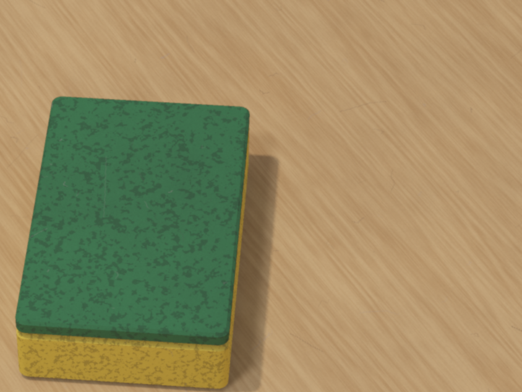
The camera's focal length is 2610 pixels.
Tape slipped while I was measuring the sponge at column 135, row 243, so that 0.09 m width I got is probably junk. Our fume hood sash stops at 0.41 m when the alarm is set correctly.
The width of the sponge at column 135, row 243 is 0.07 m.
